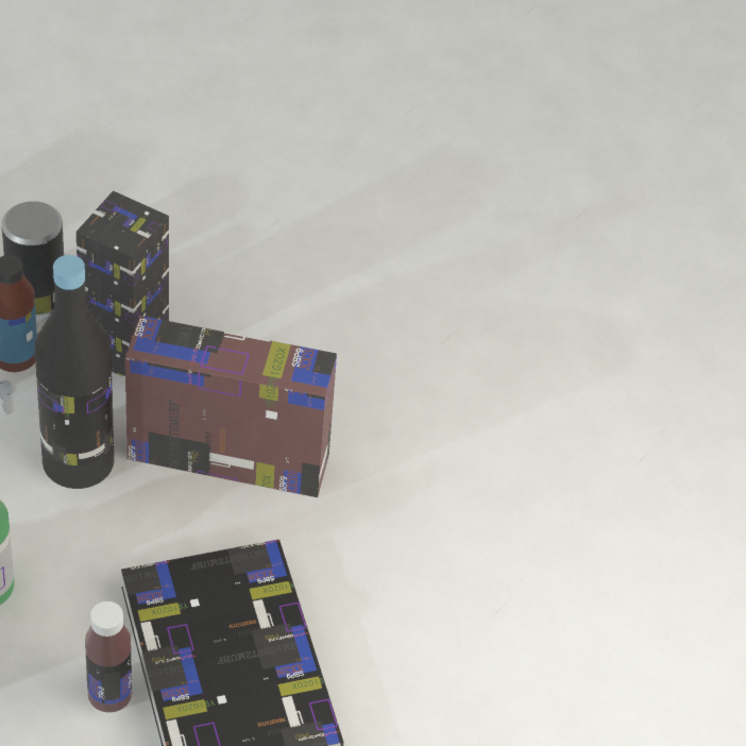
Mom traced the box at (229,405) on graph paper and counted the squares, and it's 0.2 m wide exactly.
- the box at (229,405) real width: 0.2 m
